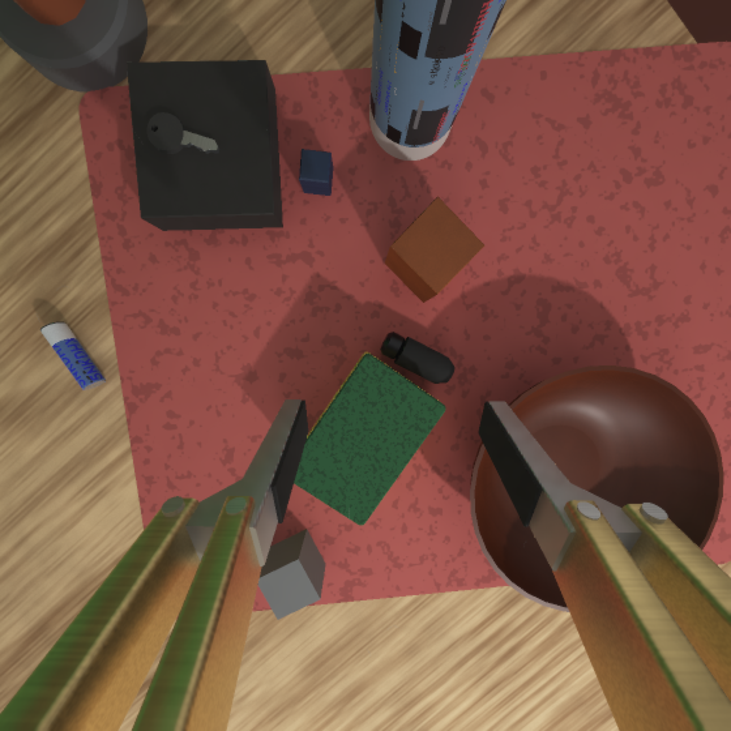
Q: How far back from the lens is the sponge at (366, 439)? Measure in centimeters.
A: 19.1
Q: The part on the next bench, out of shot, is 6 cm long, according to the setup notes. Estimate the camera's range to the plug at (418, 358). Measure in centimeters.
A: 20.6
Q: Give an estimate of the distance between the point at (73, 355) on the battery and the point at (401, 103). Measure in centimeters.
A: 27
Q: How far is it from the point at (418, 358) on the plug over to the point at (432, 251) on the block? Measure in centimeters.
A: 6.9
